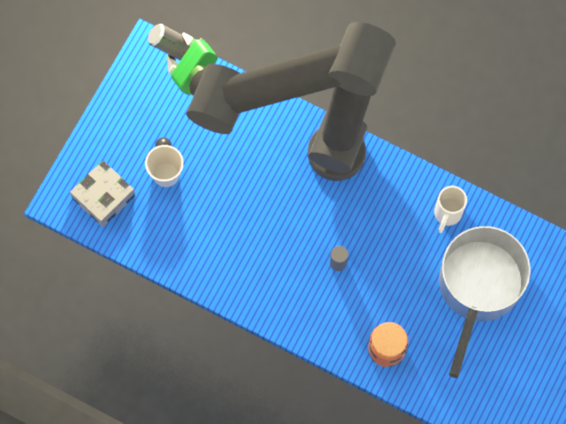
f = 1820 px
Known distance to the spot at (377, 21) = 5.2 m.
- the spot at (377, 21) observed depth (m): 5.2
